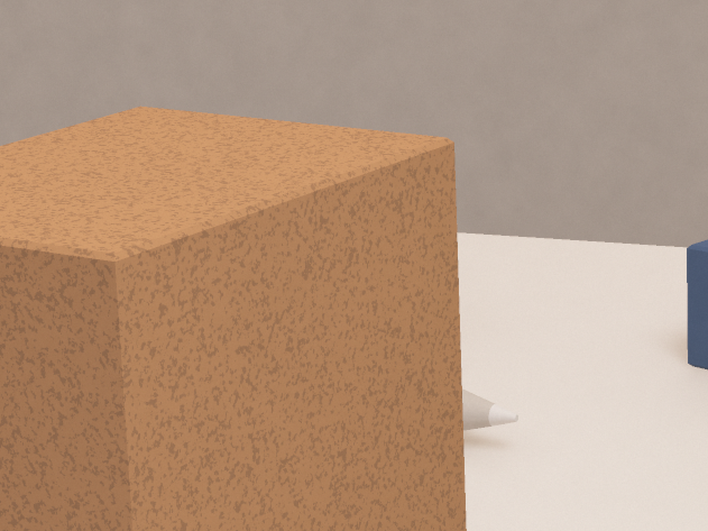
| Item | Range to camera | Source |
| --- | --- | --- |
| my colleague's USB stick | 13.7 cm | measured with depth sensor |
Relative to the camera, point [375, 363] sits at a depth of 37.9 cm.
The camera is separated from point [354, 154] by 38.1 cm.
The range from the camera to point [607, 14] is 369 cm.
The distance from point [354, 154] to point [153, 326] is 5.6 cm.
